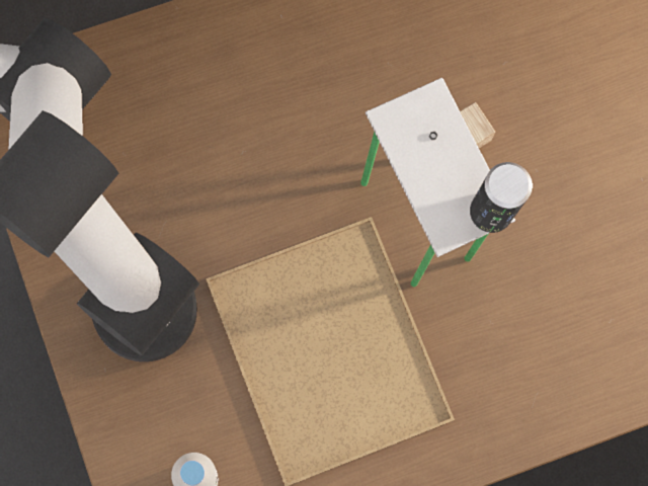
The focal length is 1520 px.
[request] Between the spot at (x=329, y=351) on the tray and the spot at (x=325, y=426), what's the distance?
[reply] About 0.3 ft.
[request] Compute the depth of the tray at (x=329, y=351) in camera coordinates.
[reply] About 6.8 ft.
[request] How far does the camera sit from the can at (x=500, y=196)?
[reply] About 5.5 ft.
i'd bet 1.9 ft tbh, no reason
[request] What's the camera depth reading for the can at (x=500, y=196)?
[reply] About 5.5 ft.
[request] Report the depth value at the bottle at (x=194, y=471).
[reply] About 6.2 ft.
